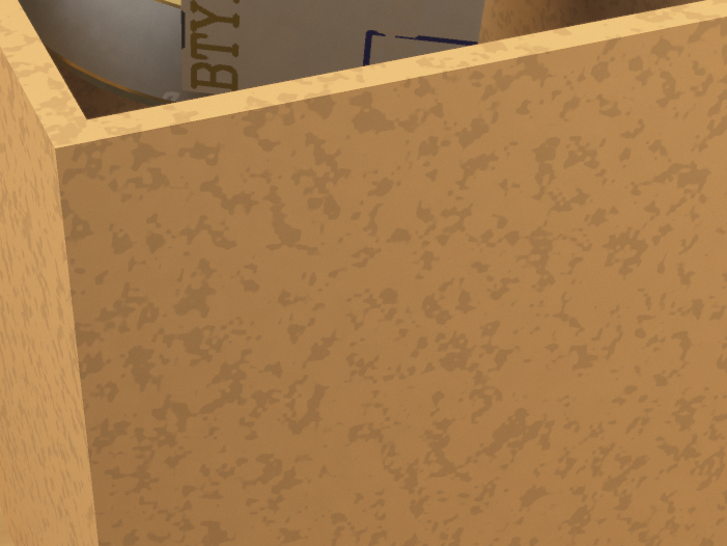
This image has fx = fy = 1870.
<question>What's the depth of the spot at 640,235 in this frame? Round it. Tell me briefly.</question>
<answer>Roughly 34 cm from the viewpoint.</answer>
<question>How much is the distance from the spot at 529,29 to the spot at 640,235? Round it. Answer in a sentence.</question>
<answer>It's about 24 cm.</answer>
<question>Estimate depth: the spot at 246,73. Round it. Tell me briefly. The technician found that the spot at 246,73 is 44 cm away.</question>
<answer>44 cm.</answer>
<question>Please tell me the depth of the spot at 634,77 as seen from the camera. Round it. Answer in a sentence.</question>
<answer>It's 32 cm away.</answer>
